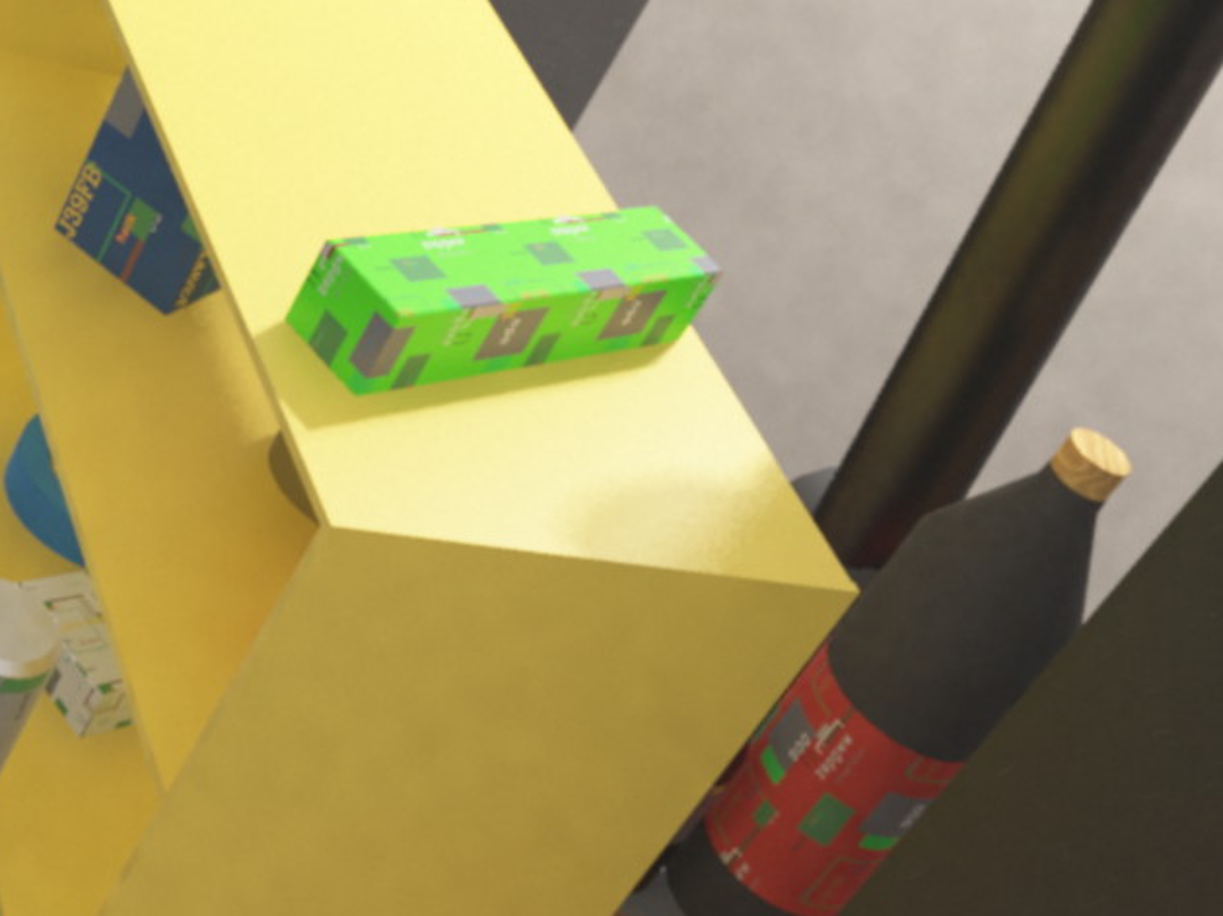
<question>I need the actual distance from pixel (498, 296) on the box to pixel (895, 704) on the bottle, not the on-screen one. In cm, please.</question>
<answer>32.8</answer>
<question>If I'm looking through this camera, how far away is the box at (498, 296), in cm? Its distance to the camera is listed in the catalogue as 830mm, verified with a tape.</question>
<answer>83</answer>
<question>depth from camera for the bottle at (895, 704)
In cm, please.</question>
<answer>103.6</answer>
